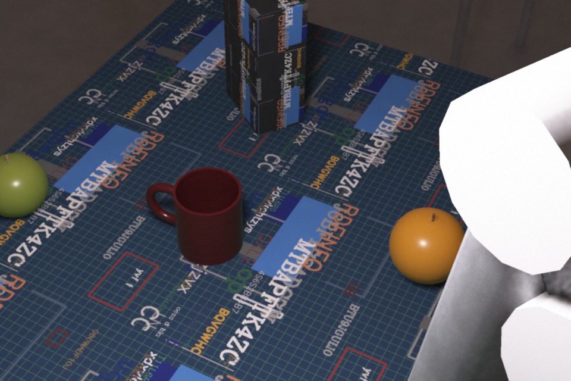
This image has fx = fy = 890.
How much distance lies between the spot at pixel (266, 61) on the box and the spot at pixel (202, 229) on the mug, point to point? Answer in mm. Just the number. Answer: 225
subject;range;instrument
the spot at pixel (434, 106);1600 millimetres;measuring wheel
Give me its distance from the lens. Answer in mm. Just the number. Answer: 1600
